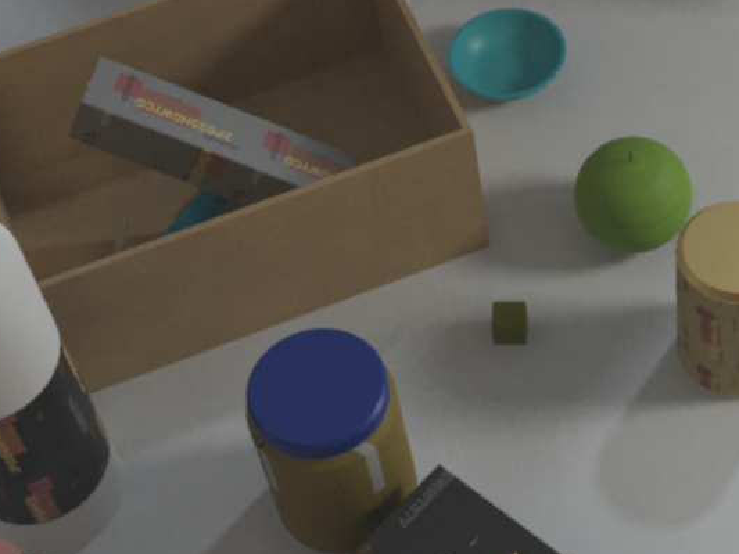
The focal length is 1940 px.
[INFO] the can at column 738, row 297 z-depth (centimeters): 110.7
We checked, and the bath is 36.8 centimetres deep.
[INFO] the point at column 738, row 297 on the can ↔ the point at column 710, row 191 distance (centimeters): 19.3
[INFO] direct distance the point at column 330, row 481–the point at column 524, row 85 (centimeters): 38.8
